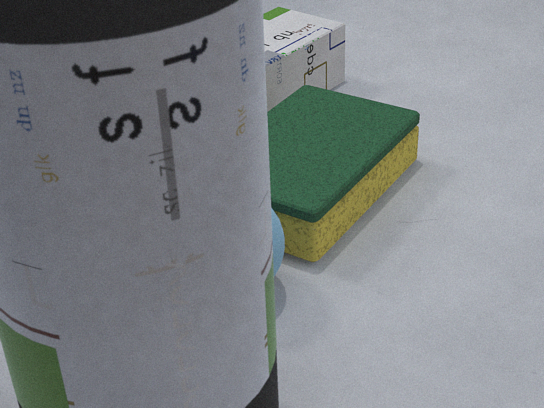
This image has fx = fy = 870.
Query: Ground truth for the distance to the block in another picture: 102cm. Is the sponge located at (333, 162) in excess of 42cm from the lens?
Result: no
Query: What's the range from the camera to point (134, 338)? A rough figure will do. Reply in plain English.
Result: Point (134, 338) is at a depth of 20cm.
